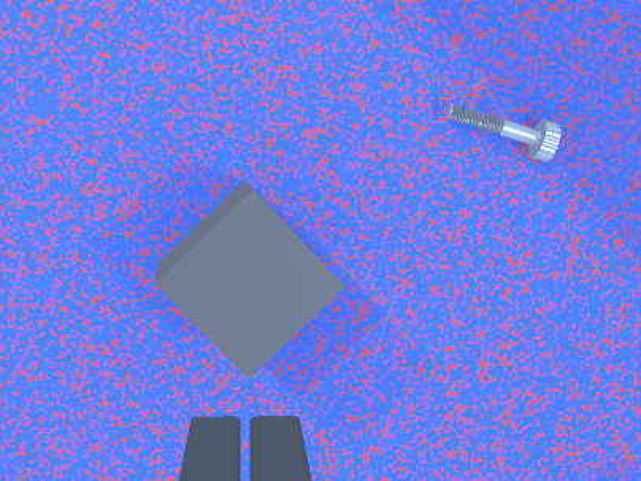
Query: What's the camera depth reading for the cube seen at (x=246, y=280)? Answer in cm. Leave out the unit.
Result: 21.3
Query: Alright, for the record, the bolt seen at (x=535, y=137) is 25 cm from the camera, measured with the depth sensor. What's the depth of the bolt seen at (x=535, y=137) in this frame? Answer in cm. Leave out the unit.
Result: 25
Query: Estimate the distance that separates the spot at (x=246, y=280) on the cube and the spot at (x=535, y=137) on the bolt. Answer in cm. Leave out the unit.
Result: 8.4
